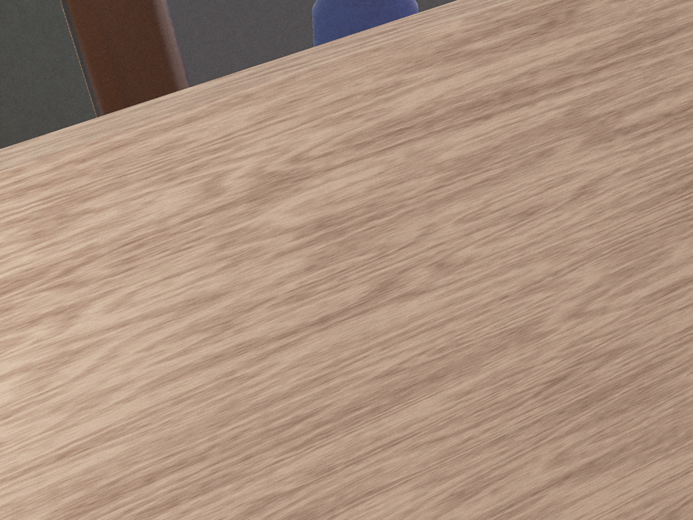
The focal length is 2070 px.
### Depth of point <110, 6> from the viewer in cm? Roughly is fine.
126 cm.

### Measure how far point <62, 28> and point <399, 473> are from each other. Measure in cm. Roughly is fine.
169 cm.

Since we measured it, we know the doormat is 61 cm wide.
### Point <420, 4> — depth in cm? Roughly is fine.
289 cm.

